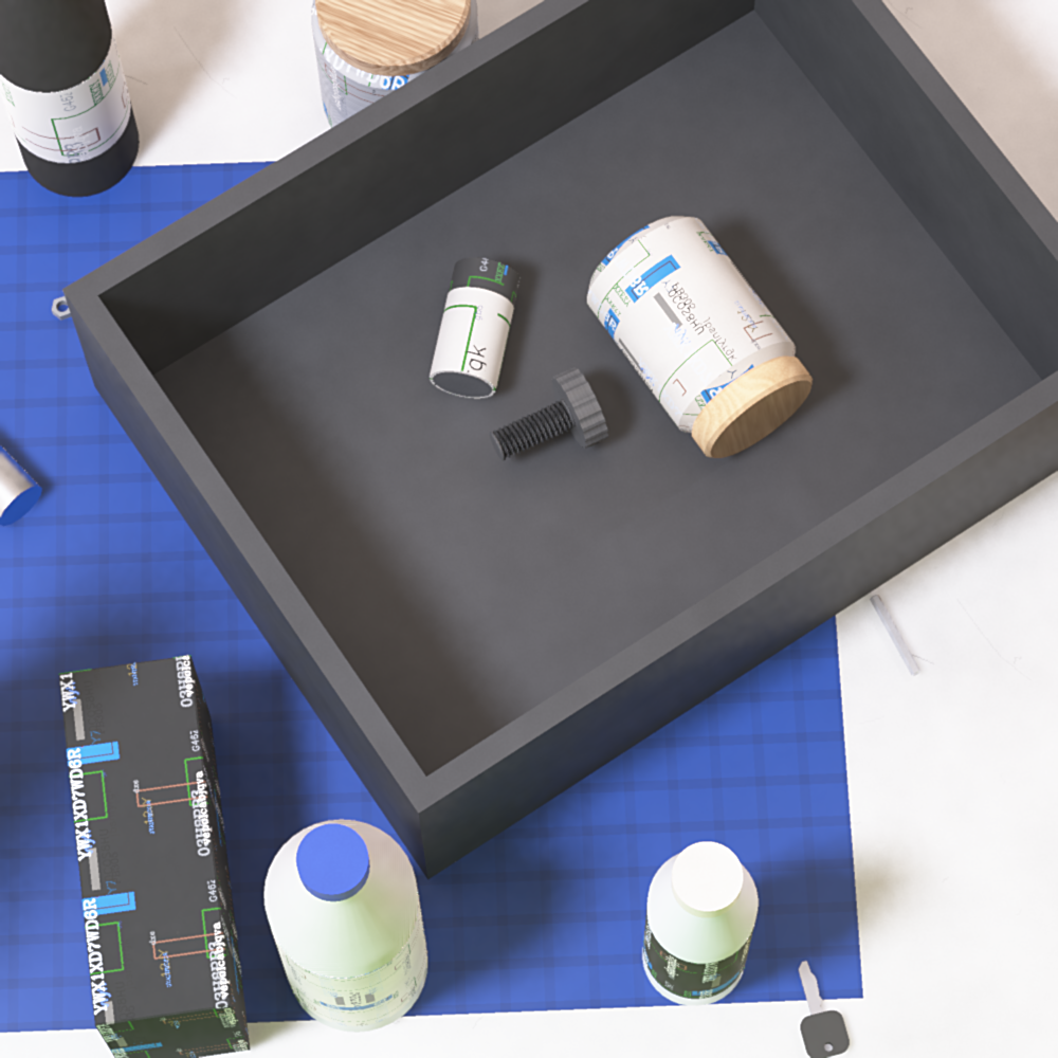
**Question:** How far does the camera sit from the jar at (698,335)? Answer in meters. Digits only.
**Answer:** 1.64

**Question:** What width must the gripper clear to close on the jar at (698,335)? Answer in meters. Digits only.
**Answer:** 0.07

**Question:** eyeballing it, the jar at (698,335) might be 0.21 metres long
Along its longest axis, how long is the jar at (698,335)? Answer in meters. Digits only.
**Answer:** 0.12

